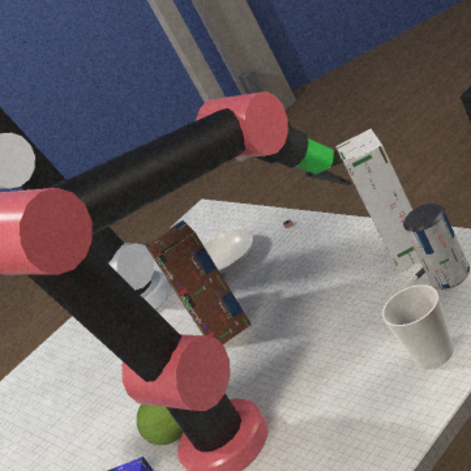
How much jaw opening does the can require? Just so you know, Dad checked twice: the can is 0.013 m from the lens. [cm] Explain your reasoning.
0.013 m can't be right, so I'll go by the picture.
Depth ~ 145.6 cm
Edge pixels: (418, 255), (456, 237)
Size in pixels = sqrt((456 - 418)**2 + (255 - 237)**2) = 42 px
Focal length ~ 970 px
Physical size = depth * size in pixels / focal length = 145.6 * 42 / 970 = 6.3 cm
